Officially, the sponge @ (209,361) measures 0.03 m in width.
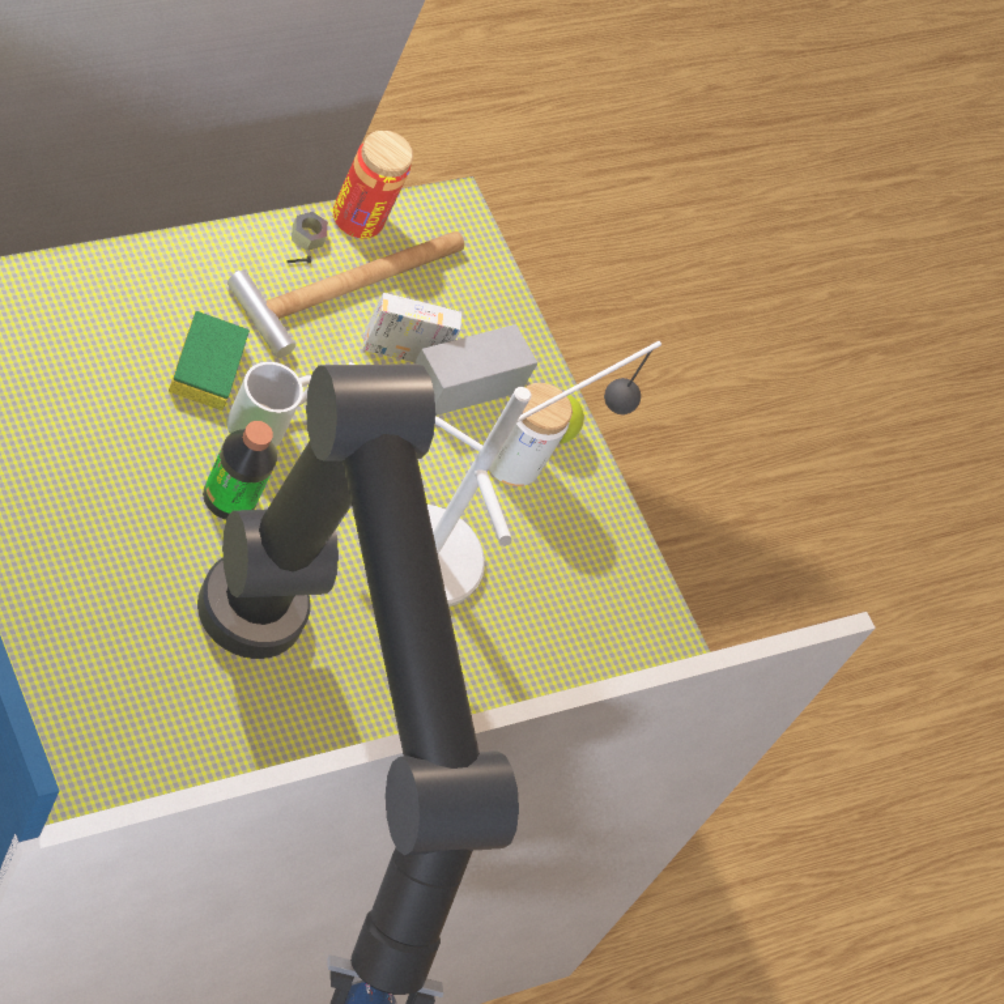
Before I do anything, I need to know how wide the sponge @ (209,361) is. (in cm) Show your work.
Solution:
Actual span = 3.0 cm (given)
So the width is 3.0 cm.
